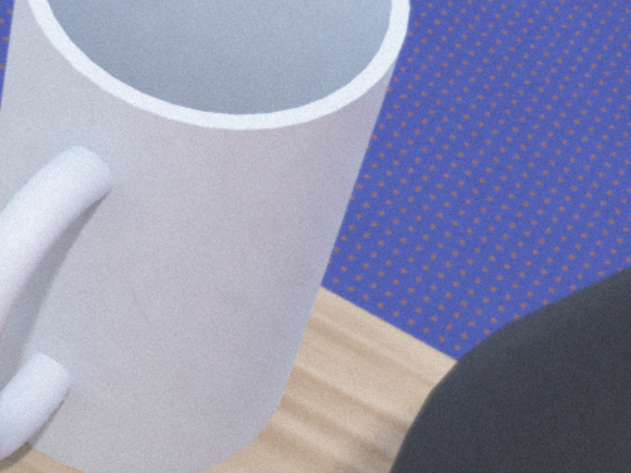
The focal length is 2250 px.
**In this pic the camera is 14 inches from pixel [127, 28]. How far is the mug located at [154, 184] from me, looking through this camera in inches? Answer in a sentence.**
That's 12.1 inches.

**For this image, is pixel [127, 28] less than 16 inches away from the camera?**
Yes.

